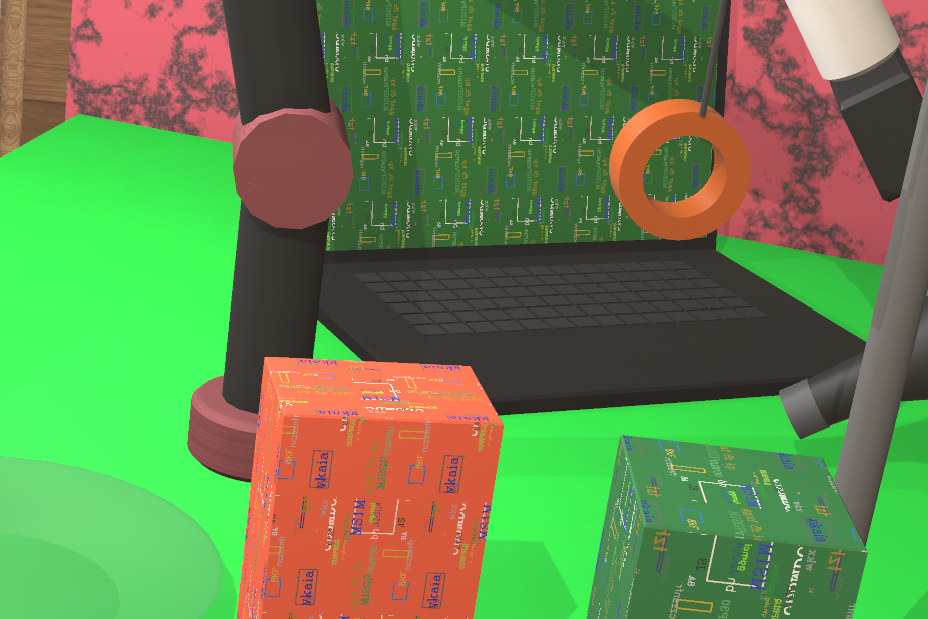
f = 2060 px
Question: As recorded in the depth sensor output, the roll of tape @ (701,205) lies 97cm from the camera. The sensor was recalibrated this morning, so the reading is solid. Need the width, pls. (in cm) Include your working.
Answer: Distance = 97.0 cm (given)
Edges: (629, 120), (728, 219)
Size in pixels = √((728 − 629)² + (219 − 120)²) = 140 px
Actual size = distance × size in pixels / focal length = 97.0 × 140 / 2060 = 6.6 cm
